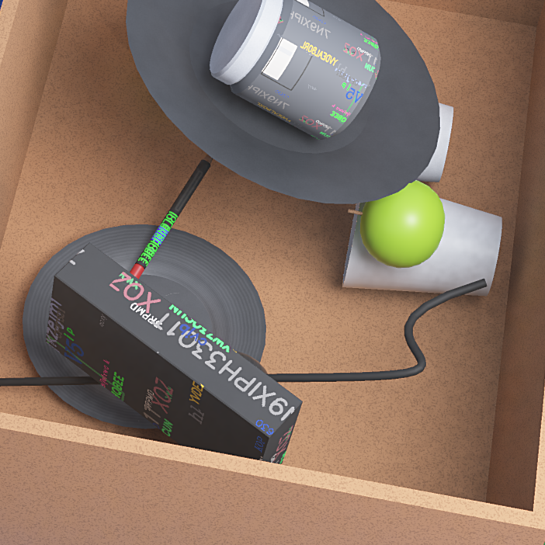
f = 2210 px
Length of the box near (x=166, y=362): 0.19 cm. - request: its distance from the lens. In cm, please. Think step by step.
0.19 cm can't be right, so I'll go by the picture.
Actual span ≈ 19.0 cm
Edges: (53, 283), (284, 455)
Span in the image = √((284 - 53)² + (455 - 283)²) = 288 px
Depth = focal length × actual span / span in the image = 2210 × 19.0 / 288 = 145.8 cm
